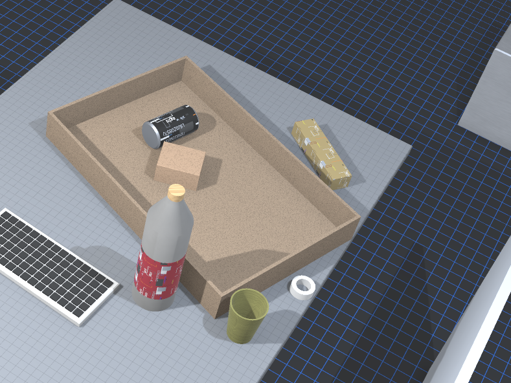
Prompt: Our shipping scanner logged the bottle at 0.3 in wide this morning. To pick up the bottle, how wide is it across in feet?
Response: Roughly 0.3 ft. The 0.3 in figure must have the wrong number or unit.

